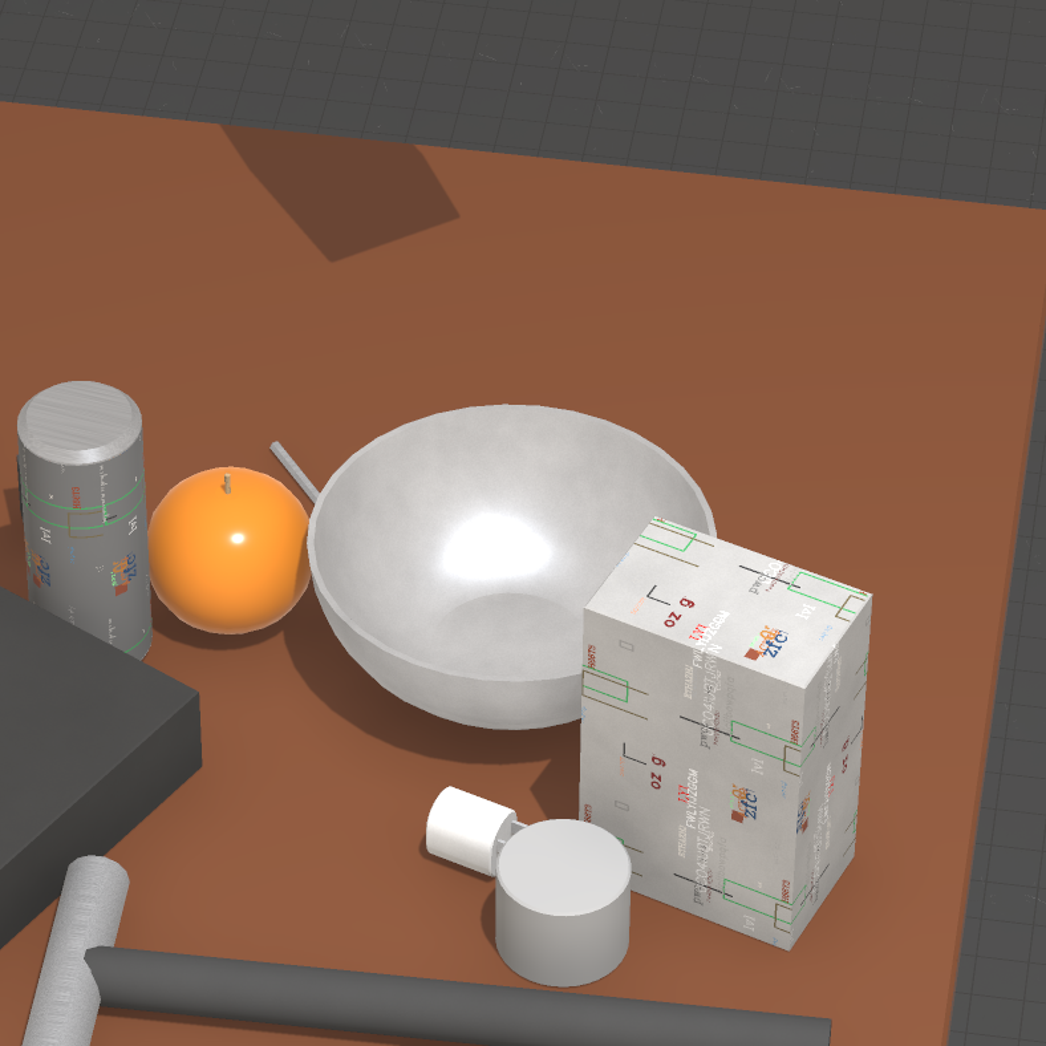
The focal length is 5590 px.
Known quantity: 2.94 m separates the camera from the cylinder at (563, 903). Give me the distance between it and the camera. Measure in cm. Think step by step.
Distance from the camera = 294.0 cm (given)
So the depth is 294.0 cm.
